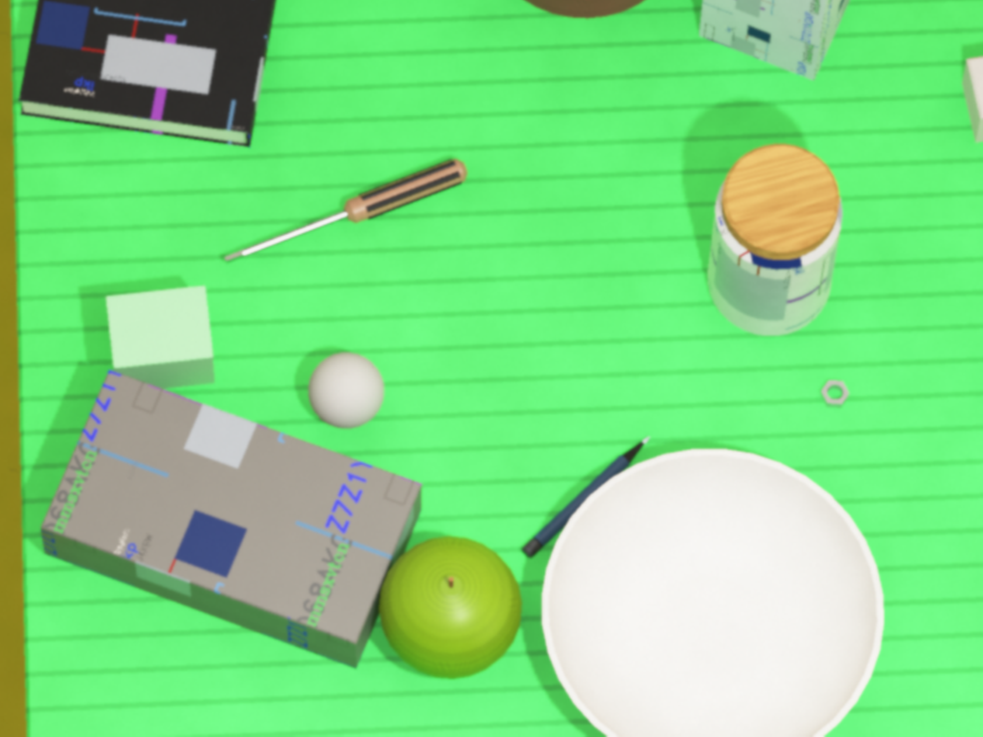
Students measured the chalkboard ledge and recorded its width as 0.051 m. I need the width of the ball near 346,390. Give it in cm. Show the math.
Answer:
Distance ~ 328.5 cm
Opposite edges: (309, 390), (384, 390)
Apparent span = 384 - 309 = 75 px
Focal length ~ 6340 px
Real span = distance * apparent span / focal length = 328.5 * 75 / 6340 = 3.9 cm
